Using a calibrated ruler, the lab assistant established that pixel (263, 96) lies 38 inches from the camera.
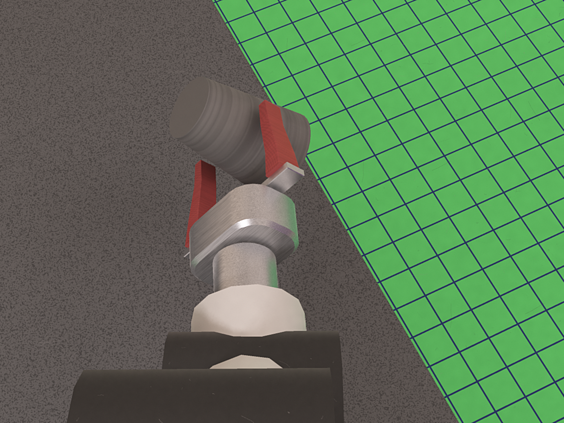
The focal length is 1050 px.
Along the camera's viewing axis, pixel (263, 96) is 38 inches out.
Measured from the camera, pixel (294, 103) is 68 inches away.
